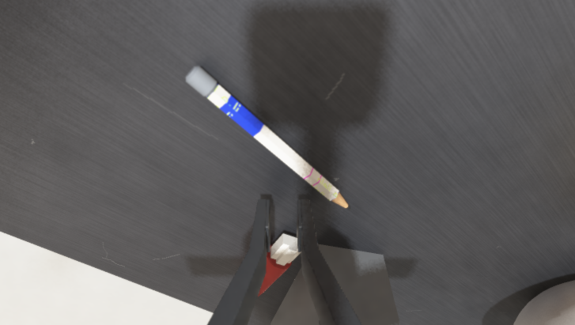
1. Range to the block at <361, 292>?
16.4 centimetres
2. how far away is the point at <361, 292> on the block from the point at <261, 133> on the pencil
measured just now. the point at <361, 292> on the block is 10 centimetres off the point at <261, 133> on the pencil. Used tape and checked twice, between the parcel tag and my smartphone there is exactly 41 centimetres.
10 centimetres
